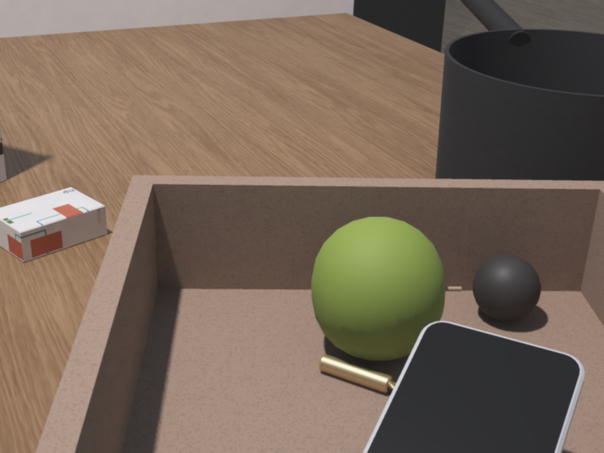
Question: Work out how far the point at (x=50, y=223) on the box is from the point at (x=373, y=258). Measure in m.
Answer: Approximately 0.251 m

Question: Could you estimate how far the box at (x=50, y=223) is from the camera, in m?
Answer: Approximately 0.591 m

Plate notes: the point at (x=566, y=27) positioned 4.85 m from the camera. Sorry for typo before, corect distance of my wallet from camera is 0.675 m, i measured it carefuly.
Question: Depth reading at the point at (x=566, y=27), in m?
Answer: 4.85 m

